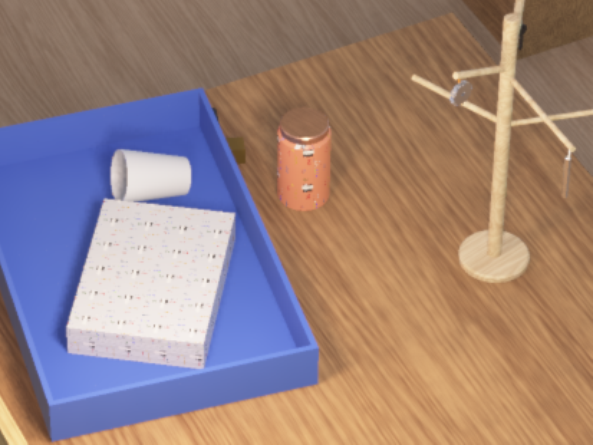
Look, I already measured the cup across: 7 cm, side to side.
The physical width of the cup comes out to 7 cm.
